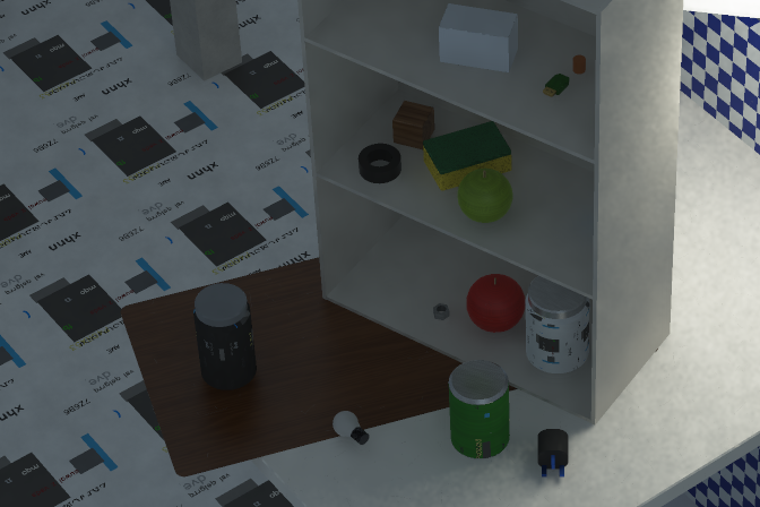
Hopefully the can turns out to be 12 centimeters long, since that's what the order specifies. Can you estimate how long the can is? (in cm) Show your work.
Distance from the camera ≈ 352.7 cm
Endpoints: (478, 360), (480, 458)
Apparent span = √((480 - 478)² + (458 - 360)²) = 98 px
Focal length ≈ 2850 px
Actual span = distance from the camera × apparent span / focal length = 352.7 × 98 / 2850 = 12.1 cm
